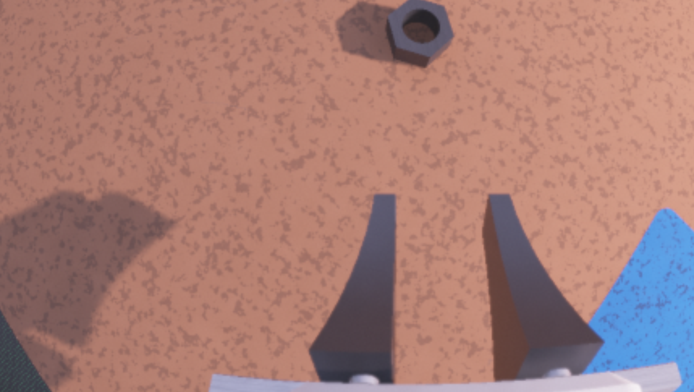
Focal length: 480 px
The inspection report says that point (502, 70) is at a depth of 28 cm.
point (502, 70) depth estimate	28 cm
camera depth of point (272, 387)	12.7 cm
